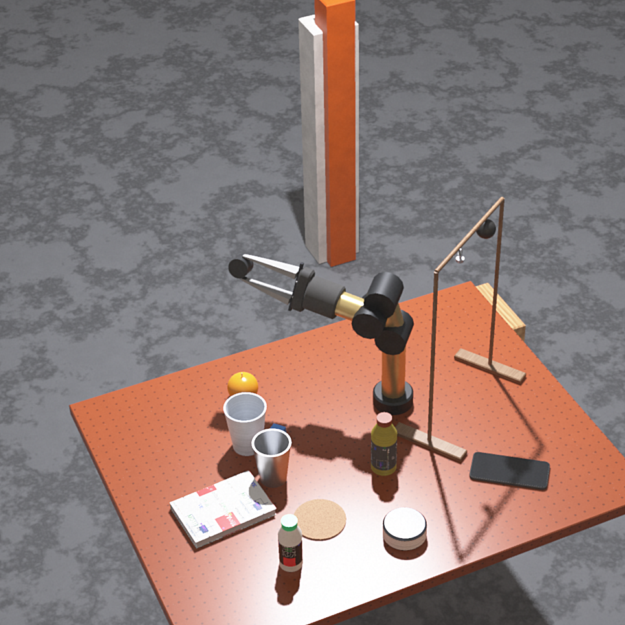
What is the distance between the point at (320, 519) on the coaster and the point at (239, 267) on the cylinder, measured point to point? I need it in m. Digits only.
0.54

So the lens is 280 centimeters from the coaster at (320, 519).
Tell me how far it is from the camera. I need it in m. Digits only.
2.8

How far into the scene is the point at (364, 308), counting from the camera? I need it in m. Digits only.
2.85

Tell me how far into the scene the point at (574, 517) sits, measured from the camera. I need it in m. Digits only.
2.8

